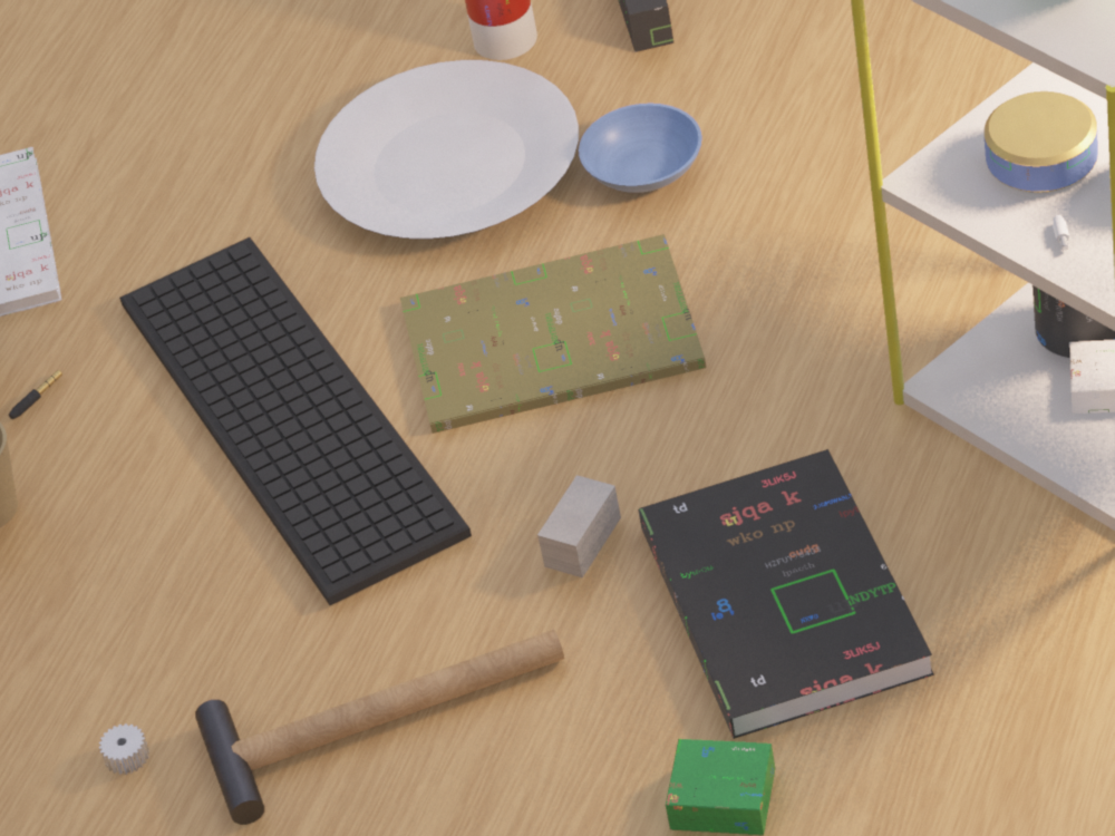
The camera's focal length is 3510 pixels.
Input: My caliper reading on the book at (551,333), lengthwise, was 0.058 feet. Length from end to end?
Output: Roughly 0.8 feet. The 0.058 feet figure must have the wrong number or unit.
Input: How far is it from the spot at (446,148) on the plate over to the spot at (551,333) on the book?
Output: 0.9 feet
